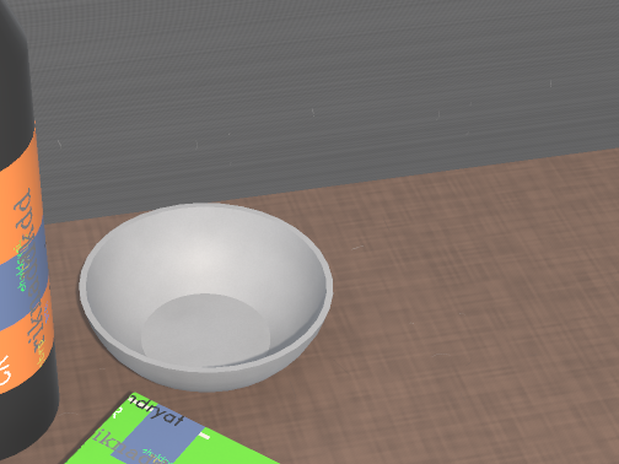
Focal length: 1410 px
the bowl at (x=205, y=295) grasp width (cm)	11.2
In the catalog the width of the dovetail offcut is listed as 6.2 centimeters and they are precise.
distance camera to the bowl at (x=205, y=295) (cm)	68.5
